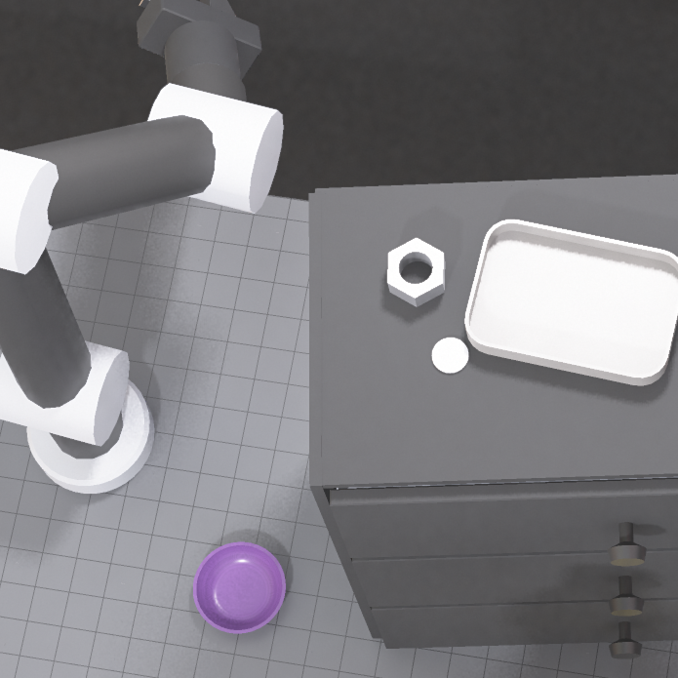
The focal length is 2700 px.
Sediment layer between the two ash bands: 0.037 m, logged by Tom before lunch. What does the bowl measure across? ~0.08 m
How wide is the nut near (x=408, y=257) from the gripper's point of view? ~0.04 m
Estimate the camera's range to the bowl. ~2.35 m
